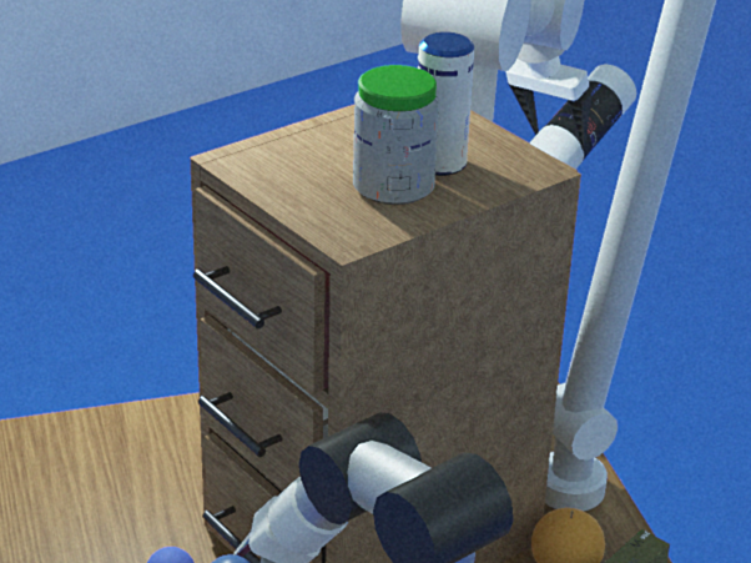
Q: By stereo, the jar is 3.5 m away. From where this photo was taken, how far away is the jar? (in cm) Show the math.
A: Depth = 350.0 cm (from the question)
So the depth is 350.0 cm.
